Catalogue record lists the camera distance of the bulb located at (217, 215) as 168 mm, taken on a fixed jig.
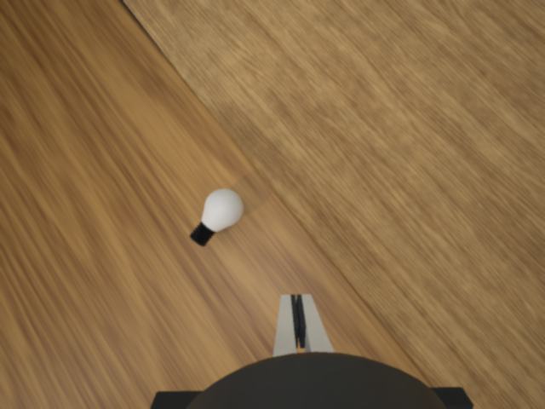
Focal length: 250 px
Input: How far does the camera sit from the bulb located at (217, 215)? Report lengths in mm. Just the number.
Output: 168
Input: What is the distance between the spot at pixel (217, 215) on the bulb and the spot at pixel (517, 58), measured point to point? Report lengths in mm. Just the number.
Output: 1144
